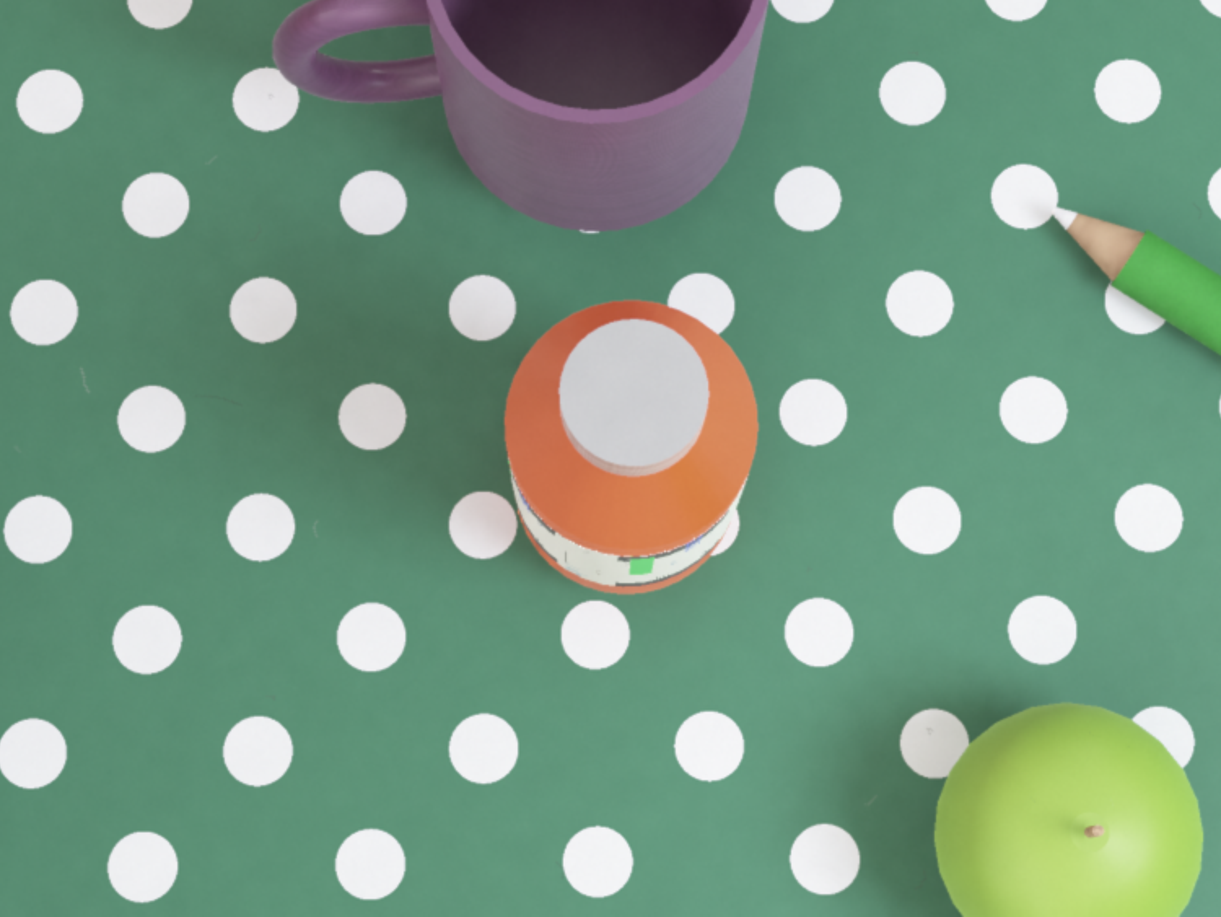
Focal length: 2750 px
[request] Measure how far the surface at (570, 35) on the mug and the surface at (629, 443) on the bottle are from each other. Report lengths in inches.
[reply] approx. 6.5 inches
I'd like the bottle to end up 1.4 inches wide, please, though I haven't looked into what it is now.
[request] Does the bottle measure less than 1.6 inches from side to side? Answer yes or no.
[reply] no
